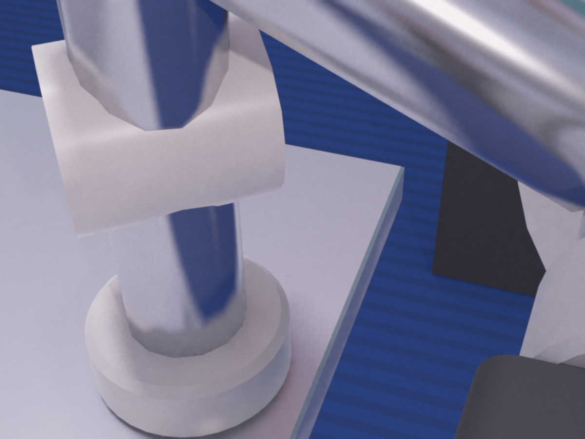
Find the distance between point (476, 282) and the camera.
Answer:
1.46 metres
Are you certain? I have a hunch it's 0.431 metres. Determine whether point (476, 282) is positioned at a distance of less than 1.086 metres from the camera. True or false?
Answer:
false
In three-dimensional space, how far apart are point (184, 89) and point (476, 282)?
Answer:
1.234 metres
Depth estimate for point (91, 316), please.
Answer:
0.402 metres
